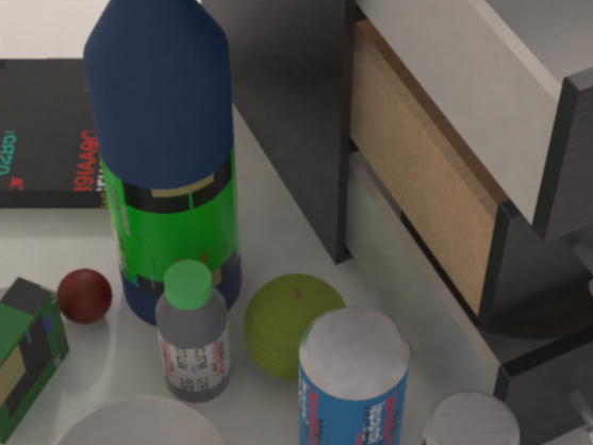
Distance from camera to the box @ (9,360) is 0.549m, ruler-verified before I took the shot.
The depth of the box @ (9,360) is 0.549m.
